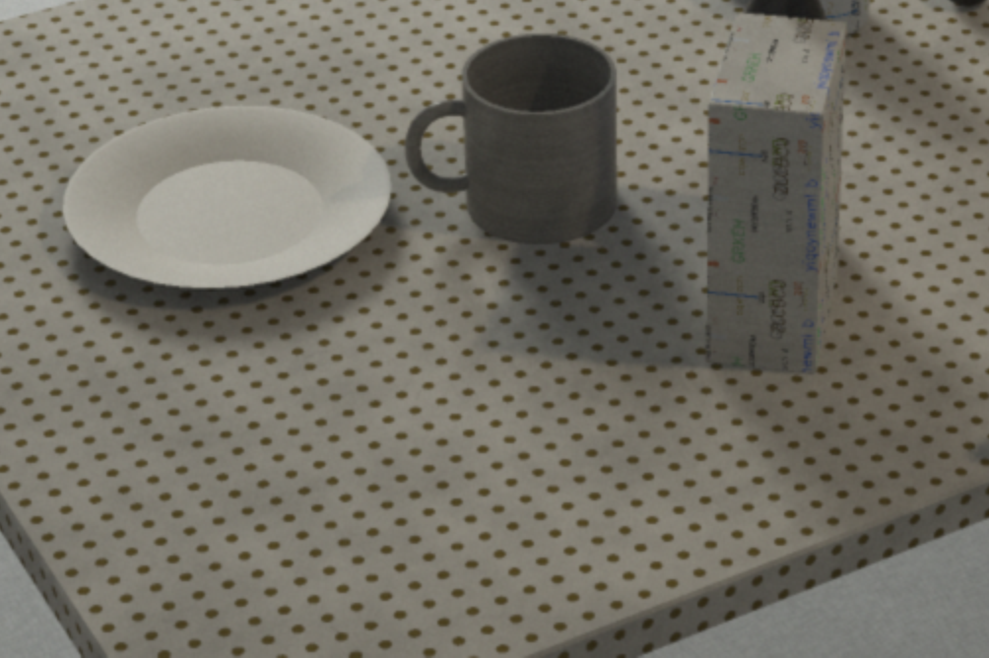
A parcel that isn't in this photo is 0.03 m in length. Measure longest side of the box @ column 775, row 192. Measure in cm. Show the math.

Distance: about 188.9 cm
Edge pixels: (767, 368), (779, 15)
Size in pixels = sqrt((779 - 767)^2 + (368 - 15)^2) = 353 px
Focal length: about 3350 px
Actual size = distance * size in pixels / focal length = 188.9 * 353 / 3350 = 19.9 cm
